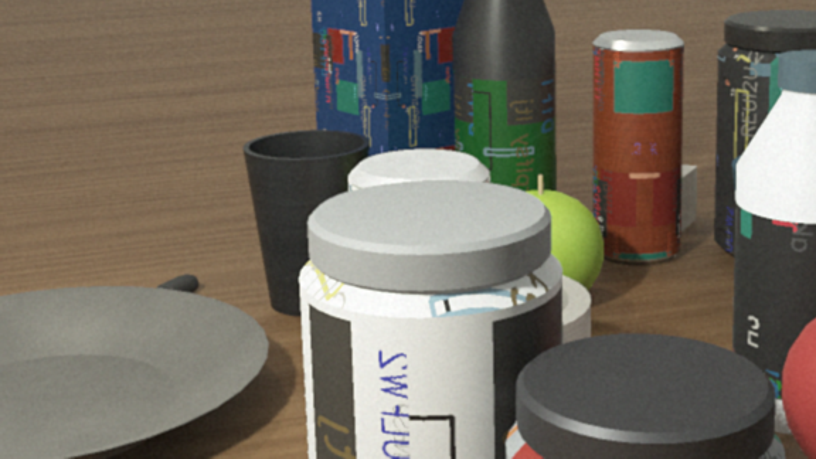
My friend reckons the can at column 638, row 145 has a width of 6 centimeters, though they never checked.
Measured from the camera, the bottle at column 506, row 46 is 75 centimeters away.
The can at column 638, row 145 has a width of 5 centimeters.
